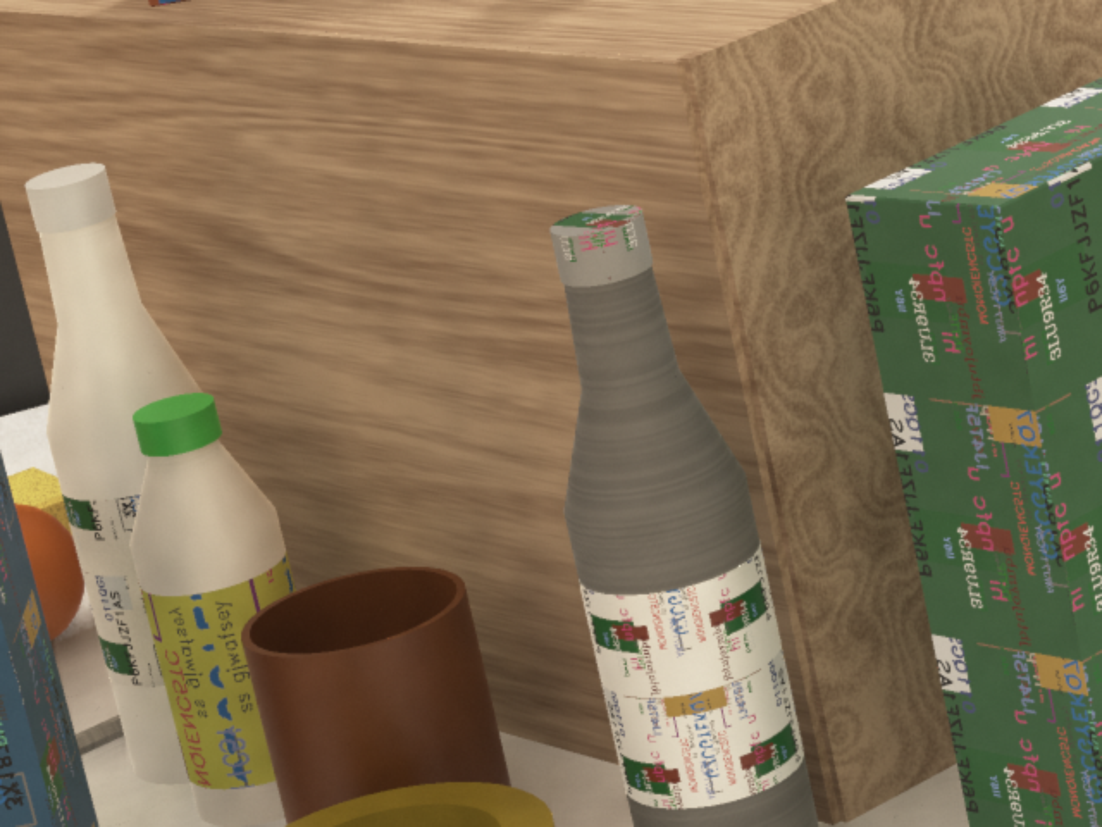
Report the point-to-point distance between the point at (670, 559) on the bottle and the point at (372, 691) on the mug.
0.14 metres
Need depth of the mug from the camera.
1.47 metres
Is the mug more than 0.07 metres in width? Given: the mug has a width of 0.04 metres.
No
